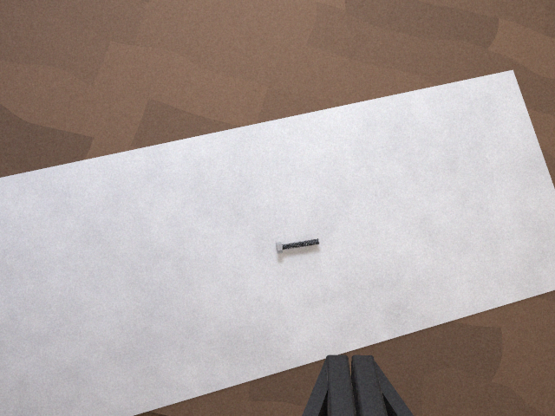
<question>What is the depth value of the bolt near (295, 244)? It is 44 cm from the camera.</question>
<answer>The distance from the camera to the bolt near (295, 244) is 44 cm.</answer>
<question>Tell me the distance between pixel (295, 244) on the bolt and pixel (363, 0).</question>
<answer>In the real scene, pixel (295, 244) on the bolt and pixel (363, 0) are separated by 30.3 cm, point to point.</answer>
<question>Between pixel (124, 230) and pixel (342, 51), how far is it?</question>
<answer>The 3D distance between pixel (342, 51) and pixel (124, 230) comes to 30.9 cm.</answer>
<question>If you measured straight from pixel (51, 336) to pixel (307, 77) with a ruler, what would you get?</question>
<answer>Between pixel (51, 336) and pixel (307, 77), the distance is 37.2 cm.</answer>
